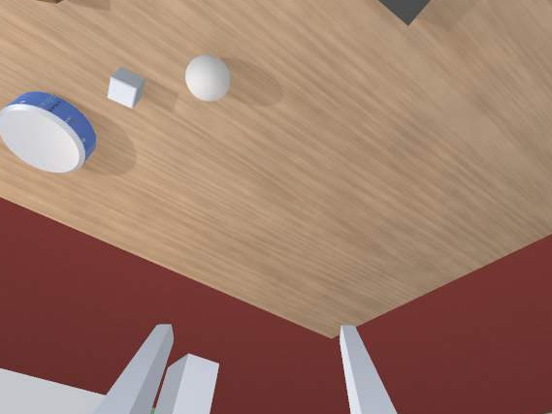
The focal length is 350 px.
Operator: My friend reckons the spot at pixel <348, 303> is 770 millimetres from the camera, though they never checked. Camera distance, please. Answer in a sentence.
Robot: The range from the camera to the spot at pixel <348, 303> is 601 millimetres.
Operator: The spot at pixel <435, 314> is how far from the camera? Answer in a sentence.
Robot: In camera coordinates, the spot at pixel <435, 314> has a depth of 2190 millimetres.
